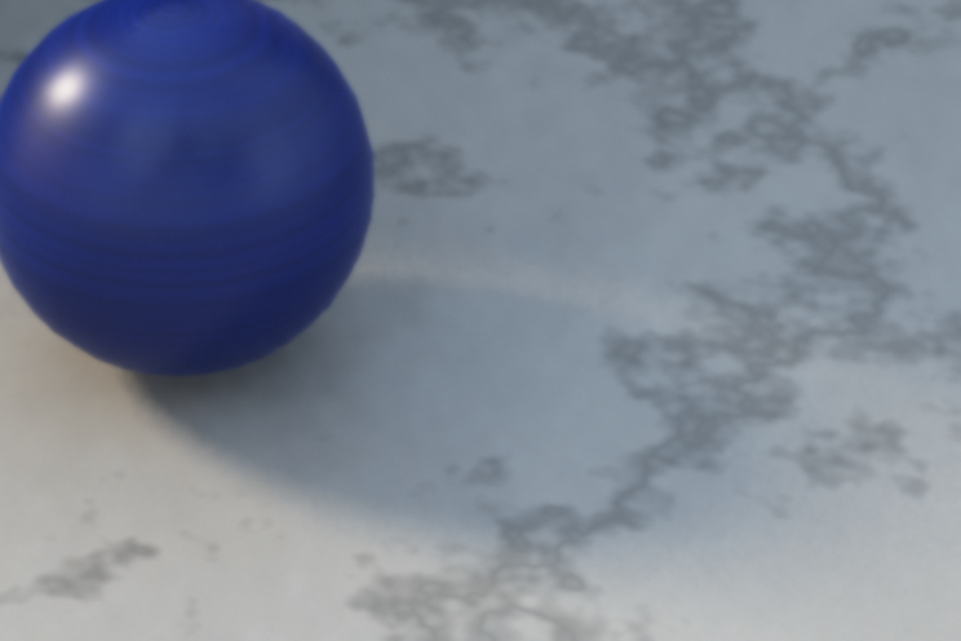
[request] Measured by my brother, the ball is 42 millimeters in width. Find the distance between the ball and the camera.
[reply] ~320 millimeters
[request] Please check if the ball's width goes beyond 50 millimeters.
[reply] no
